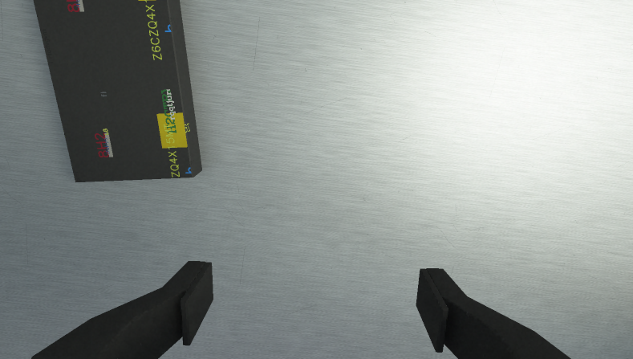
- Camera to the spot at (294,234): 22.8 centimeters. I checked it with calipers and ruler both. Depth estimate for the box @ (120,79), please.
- about 18.7 centimeters
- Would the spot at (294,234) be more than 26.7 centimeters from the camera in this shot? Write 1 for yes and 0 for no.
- 0
